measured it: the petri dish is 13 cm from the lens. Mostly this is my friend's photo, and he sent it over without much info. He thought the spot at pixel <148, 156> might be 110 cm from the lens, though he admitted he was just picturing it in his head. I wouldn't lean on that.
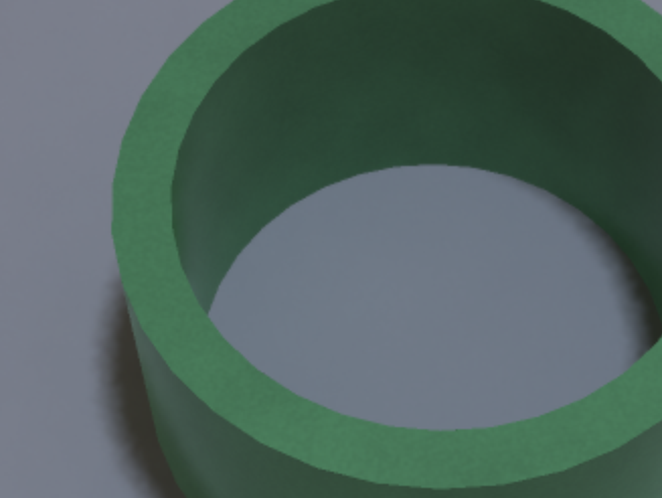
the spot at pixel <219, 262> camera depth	32 cm
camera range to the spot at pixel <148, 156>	28 cm
